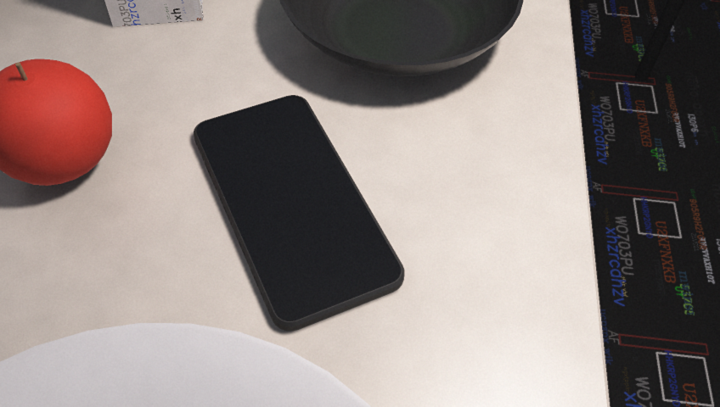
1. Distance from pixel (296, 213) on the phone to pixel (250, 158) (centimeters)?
4.8
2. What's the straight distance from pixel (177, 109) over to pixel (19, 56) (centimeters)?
12
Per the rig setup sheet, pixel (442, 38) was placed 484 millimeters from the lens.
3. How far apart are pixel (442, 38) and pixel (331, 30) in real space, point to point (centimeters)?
7.6
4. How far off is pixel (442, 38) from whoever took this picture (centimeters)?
48.4
